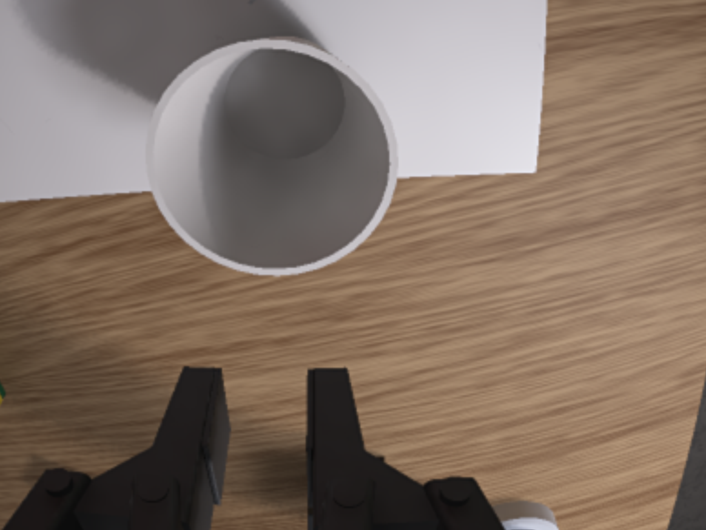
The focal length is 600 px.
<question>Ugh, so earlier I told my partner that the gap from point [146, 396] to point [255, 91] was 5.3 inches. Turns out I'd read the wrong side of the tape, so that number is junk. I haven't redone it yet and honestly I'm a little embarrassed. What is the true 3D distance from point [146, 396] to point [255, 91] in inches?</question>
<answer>Approximately 8.5 inches</answer>
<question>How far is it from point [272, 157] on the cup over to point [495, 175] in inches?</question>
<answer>Approximately 4.5 inches</answer>
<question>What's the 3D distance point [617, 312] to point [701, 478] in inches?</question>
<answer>Approximately 61.8 inches</answer>
